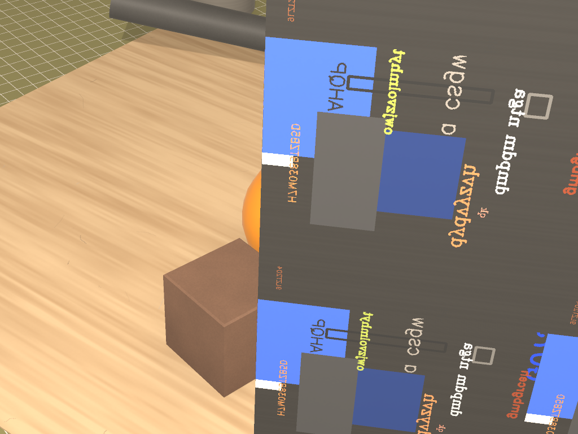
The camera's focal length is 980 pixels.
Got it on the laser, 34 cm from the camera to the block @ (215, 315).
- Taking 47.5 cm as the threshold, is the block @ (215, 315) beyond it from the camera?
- nope
